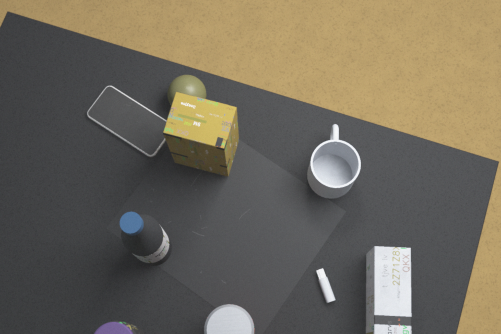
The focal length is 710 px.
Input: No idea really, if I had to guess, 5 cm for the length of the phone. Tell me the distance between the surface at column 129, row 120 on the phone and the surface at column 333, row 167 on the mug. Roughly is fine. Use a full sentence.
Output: A string stretched from the surface at column 129, row 120 on the phone to the surface at column 333, row 167 on the mug would measure 36 cm.
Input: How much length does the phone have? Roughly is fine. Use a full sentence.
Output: The span of the phone along its longest direction is 14 cm.
